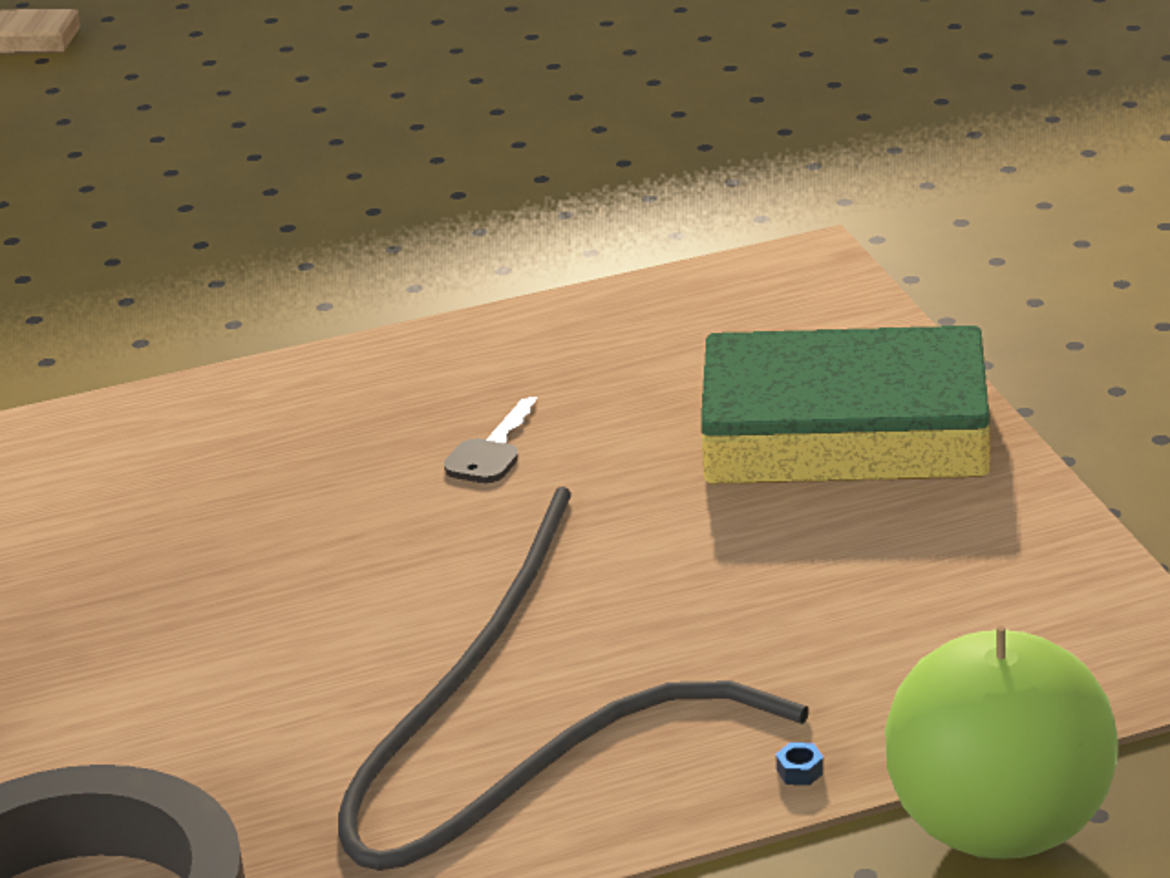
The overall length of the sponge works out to 10 cm.
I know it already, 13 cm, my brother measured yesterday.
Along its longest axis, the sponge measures 13 cm.
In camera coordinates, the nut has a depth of 117 cm.
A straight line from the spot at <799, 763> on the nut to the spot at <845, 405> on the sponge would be 22 cm long.
